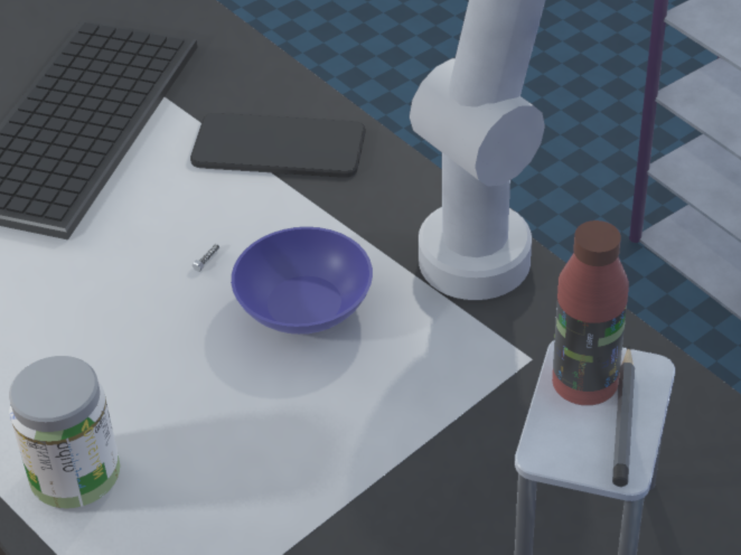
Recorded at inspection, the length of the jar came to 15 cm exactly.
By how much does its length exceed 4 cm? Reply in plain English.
That would be 11 cm.

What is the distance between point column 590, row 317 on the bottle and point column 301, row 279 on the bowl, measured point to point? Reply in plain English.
51.6 cm

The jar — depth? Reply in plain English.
It's 146.8 cm away.

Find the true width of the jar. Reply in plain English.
8.6 cm wide.

